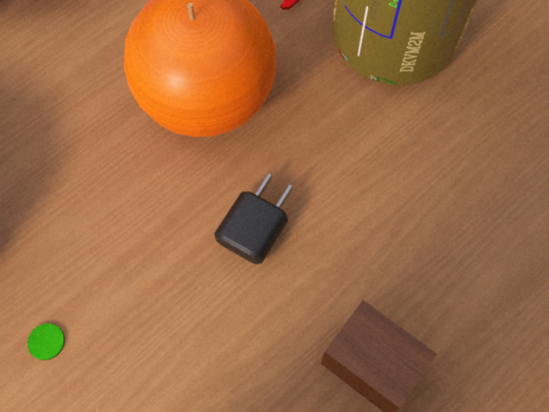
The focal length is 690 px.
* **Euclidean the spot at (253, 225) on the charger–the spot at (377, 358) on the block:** 3.6 inches
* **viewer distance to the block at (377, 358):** 12.2 inches
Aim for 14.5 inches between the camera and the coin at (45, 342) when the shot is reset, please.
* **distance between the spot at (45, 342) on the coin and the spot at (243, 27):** 7.2 inches
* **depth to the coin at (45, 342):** 13.6 inches
